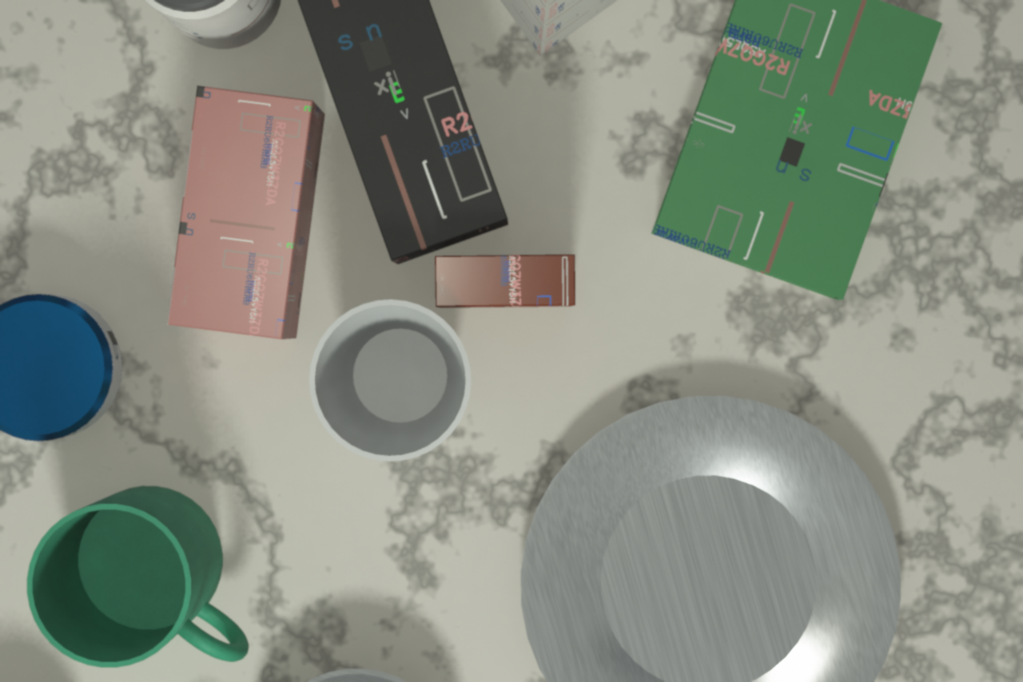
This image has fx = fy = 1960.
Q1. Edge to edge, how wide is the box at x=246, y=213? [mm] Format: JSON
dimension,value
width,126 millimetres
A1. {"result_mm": 126}

